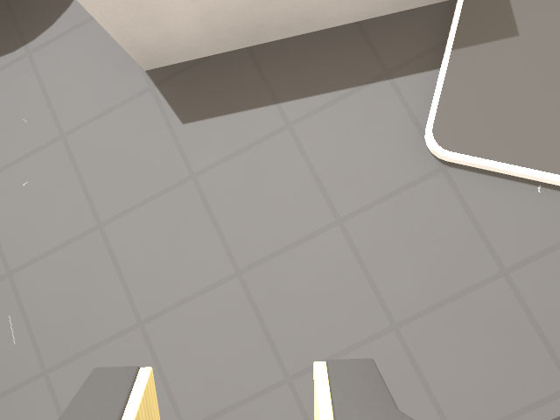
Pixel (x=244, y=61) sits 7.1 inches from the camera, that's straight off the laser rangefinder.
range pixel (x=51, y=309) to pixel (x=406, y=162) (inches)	5
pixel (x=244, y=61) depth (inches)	7.1
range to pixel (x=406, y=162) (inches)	6.5
